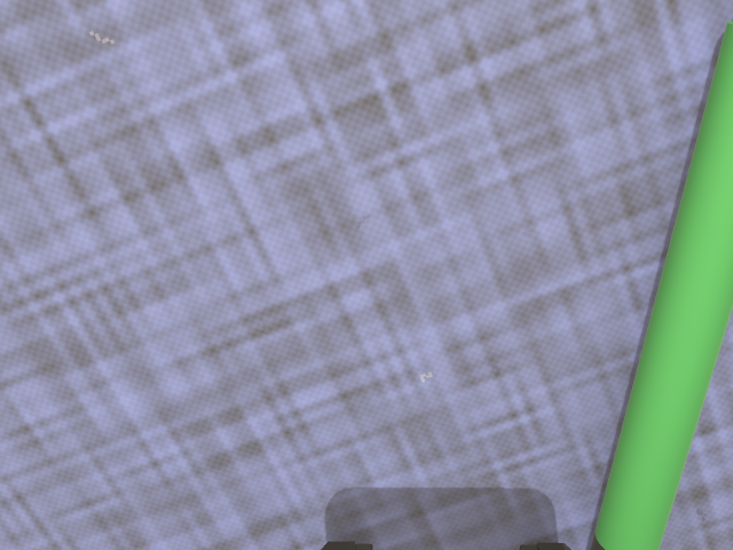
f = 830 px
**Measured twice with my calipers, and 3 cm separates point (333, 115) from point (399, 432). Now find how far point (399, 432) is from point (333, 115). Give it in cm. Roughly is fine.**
No need to estimate: it's 3 cm.

